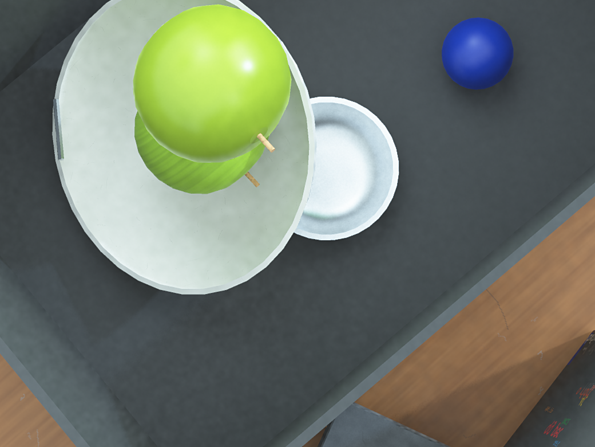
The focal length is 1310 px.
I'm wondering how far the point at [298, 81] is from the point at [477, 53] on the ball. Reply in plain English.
The distance is about 12 cm.

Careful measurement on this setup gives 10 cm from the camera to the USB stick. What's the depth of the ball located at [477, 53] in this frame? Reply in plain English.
Maybe 71.1 cm.

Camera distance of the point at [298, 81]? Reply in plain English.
Maybe 64.5 cm.

